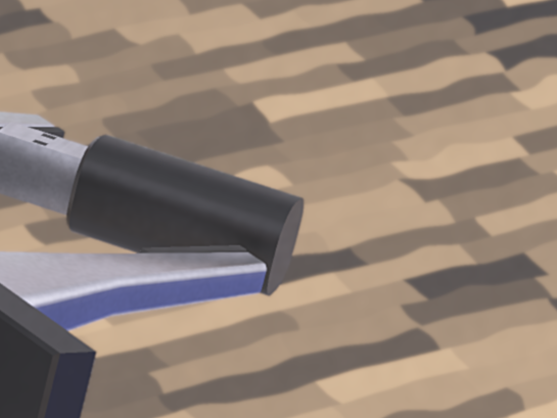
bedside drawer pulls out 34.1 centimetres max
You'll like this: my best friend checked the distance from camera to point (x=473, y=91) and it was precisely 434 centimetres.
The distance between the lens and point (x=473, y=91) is 434 centimetres.
